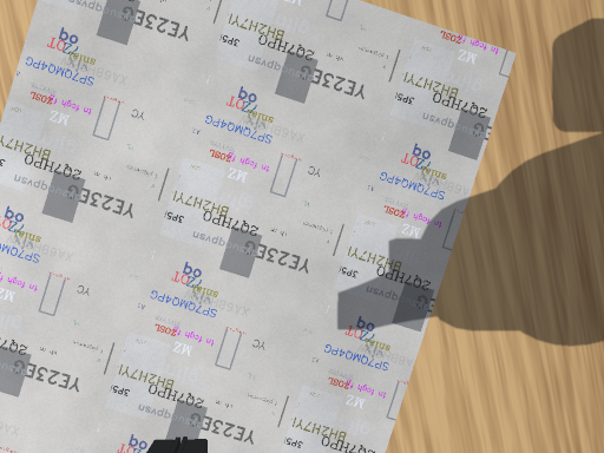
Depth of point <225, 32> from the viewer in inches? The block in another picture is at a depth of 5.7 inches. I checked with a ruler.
9.9 inches
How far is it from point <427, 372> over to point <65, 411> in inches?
6.5 inches
